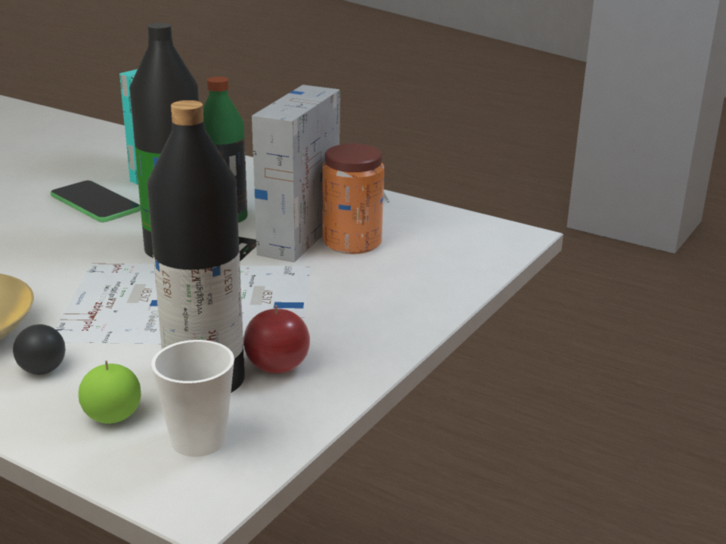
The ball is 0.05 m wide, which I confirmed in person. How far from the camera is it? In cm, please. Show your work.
True size = 5.0 cm (as stated)
Opposite edges: (13, 349), (65, 349)
Size in the image = 65 - 13 = 52 px
Focal length: about 980 px
Depth = focal length * true size / size in the image = 980 * 5.0 / 52 = 94.2 cm
